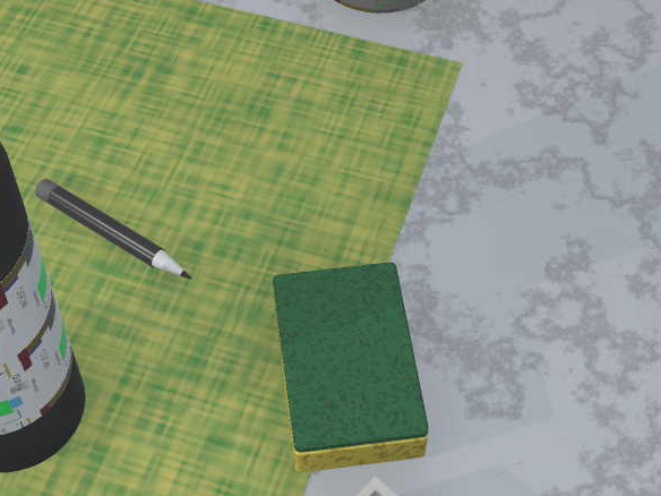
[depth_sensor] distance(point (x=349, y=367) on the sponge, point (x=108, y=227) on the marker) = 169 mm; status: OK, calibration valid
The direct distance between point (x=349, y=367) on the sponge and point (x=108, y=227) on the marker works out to 169 mm.
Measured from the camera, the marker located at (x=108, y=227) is 703 mm away.
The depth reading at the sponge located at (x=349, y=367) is 630 mm.
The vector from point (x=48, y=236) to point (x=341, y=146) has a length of 180 mm.
